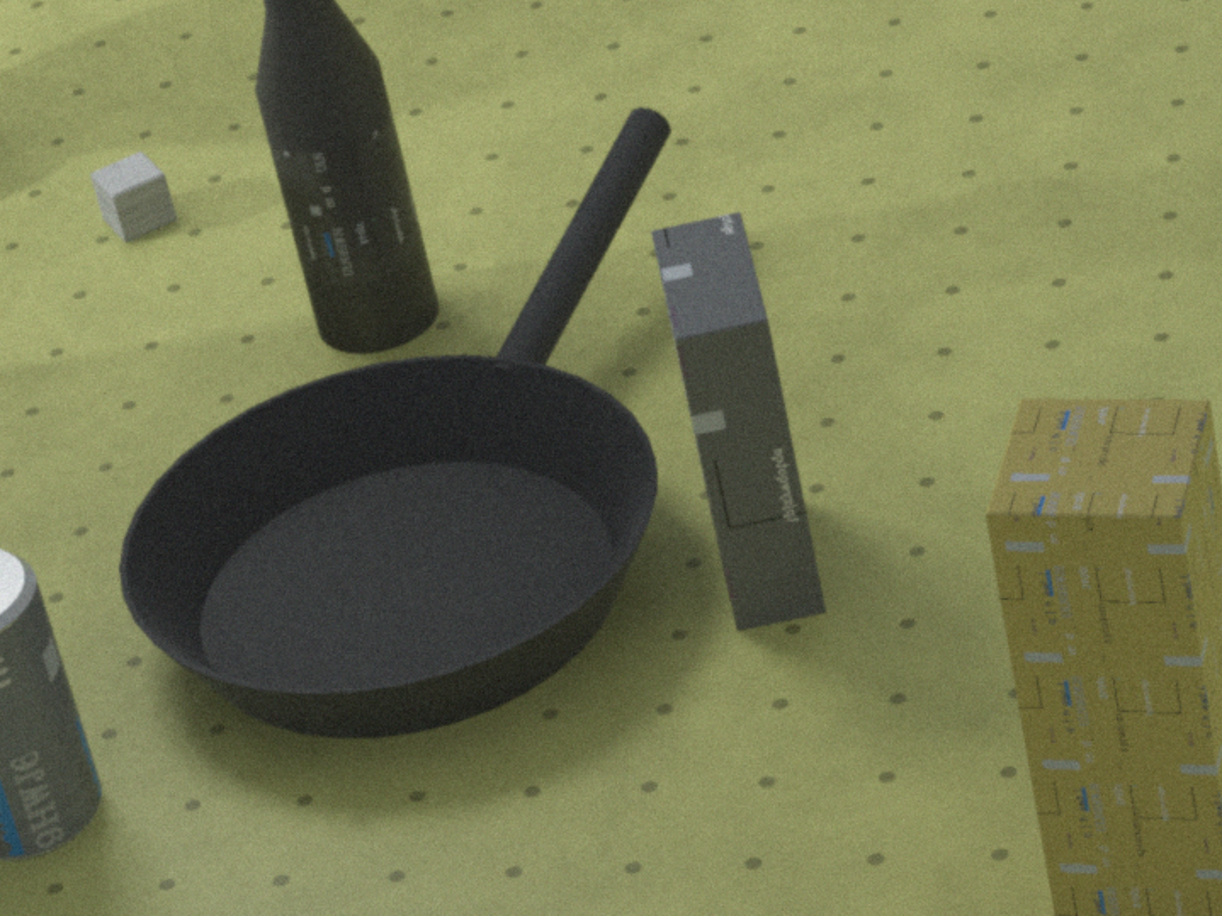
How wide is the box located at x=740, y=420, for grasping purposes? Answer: 0.04 metres.
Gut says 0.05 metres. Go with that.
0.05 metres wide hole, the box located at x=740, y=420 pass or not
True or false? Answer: True.
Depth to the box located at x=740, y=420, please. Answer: 1.87 metres.
